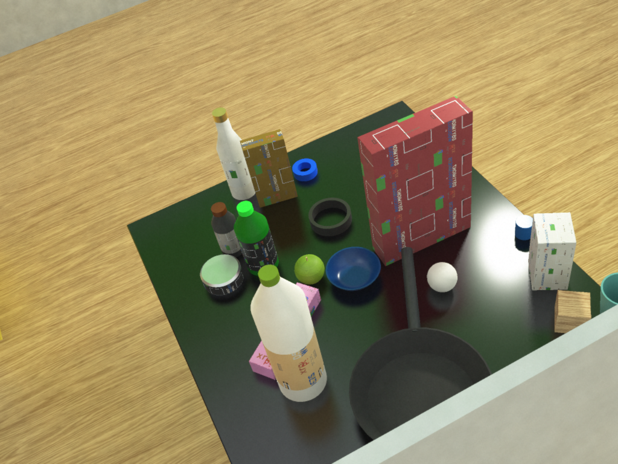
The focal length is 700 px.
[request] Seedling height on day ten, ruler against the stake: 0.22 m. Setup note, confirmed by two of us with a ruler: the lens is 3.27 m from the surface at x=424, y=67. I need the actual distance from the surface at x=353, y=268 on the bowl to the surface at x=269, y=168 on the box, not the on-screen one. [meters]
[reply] 0.33
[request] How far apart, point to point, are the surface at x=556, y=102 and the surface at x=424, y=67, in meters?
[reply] 0.63
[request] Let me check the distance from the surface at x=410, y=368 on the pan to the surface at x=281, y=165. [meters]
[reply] 0.6
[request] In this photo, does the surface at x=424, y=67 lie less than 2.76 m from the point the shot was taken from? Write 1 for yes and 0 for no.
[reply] 0
